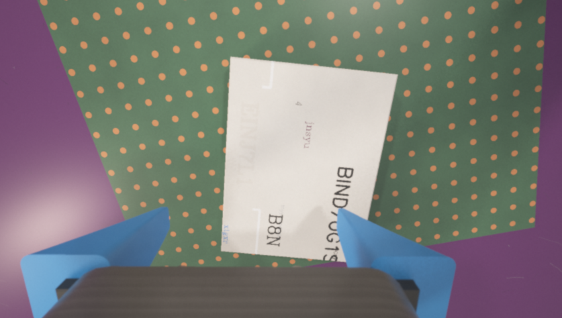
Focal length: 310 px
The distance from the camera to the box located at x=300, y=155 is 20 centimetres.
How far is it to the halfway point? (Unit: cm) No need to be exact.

10

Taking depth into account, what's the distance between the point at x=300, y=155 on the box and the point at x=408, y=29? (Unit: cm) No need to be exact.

11

